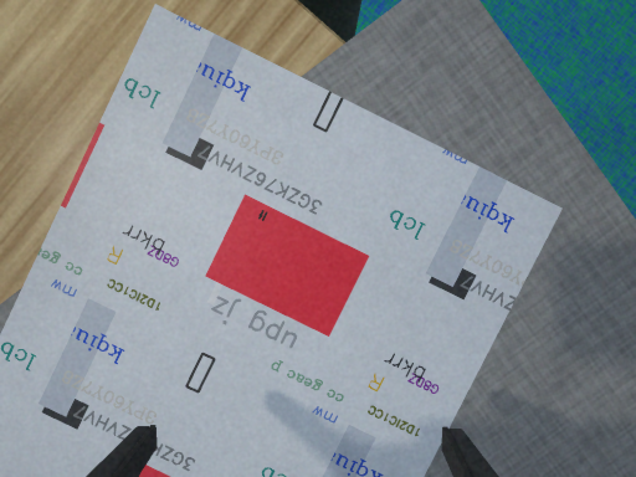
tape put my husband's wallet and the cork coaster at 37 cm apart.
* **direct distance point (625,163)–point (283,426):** 117.1 cm.
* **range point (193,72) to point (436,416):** 19.7 cm.
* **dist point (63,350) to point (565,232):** 24.2 cm.
